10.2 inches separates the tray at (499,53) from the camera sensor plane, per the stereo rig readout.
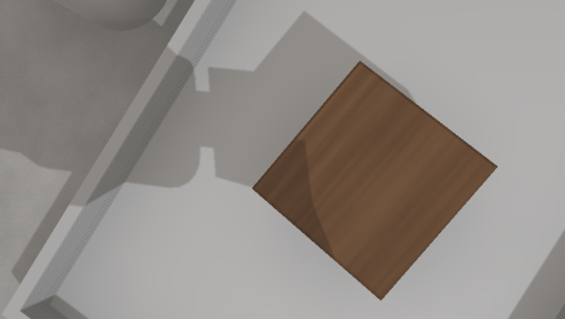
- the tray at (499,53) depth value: 10.2 inches
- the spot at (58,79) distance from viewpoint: 11.8 inches
